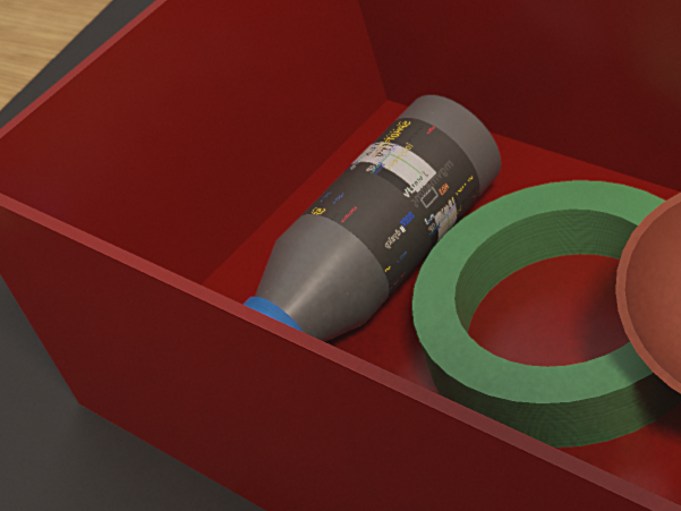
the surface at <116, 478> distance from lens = 51.2 cm
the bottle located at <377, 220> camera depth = 51 cm
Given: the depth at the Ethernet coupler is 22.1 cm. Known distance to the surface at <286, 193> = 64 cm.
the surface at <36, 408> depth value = 59.2 cm
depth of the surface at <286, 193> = 64 cm
